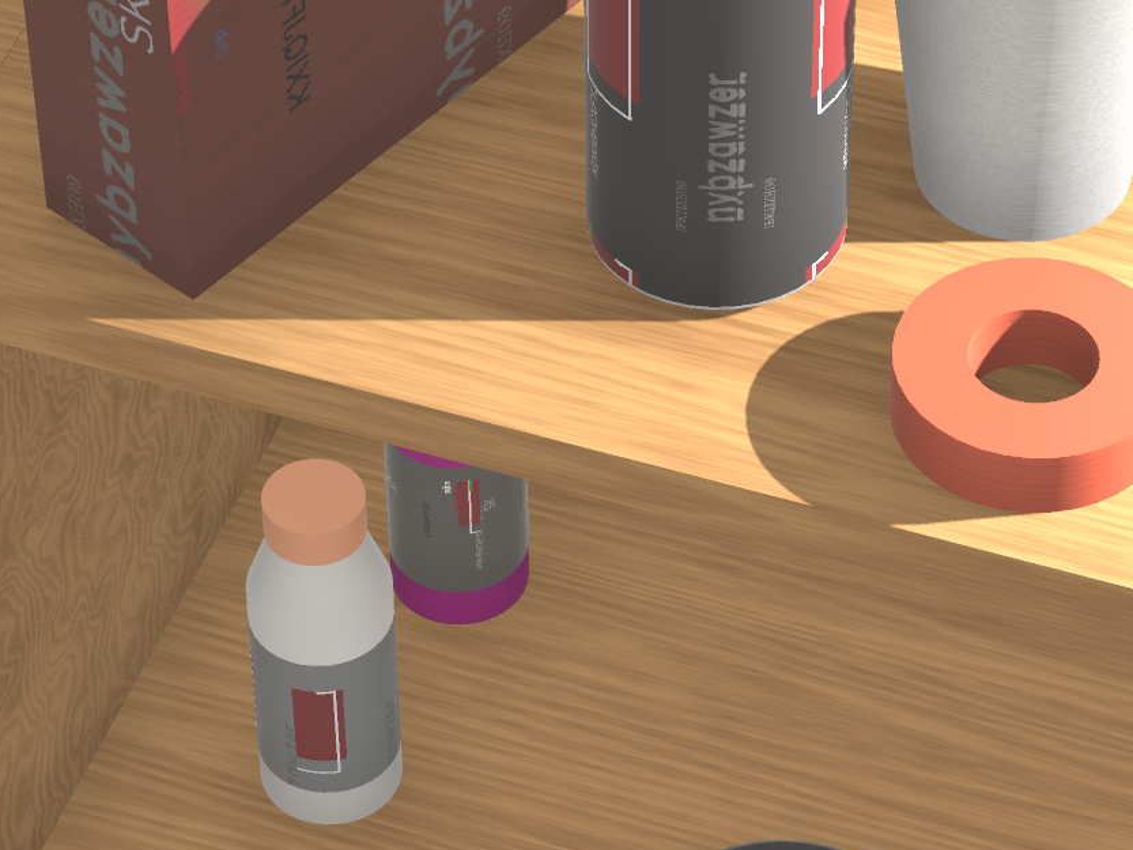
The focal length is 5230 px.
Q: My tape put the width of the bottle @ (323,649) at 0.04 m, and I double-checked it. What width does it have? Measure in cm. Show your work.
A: True size ≈ 4.0 cm, as given
Answer: 4.0 cm
